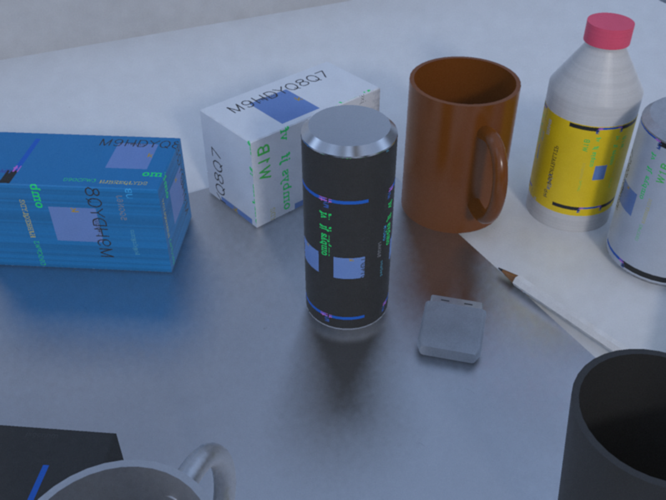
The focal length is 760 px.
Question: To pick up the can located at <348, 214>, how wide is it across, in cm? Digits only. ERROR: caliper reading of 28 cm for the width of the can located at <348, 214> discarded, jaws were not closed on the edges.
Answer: 5

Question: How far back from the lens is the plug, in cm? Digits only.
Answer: 47

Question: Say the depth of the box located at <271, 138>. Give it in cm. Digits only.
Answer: 53

